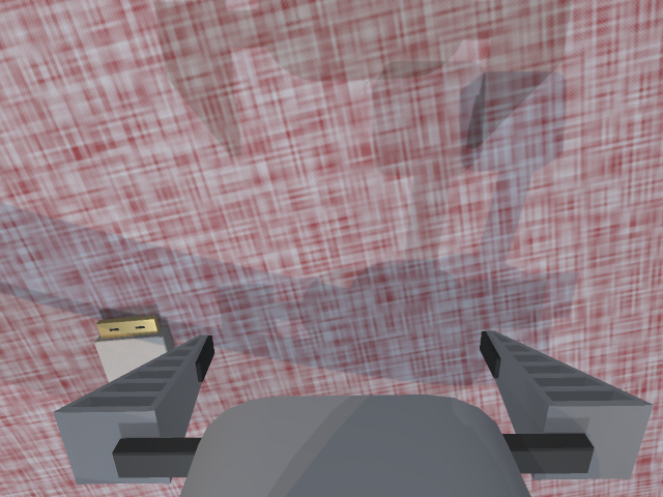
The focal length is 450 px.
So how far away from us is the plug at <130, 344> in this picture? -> about 9.8in
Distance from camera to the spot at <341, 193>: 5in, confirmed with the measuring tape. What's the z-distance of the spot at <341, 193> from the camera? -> 5in
